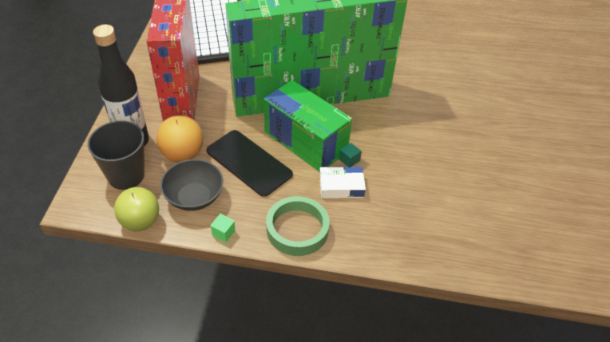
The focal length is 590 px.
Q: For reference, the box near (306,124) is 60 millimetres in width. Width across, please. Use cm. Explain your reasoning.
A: Real span = 6.0 cm, as given
So the width is 6.0 cm.
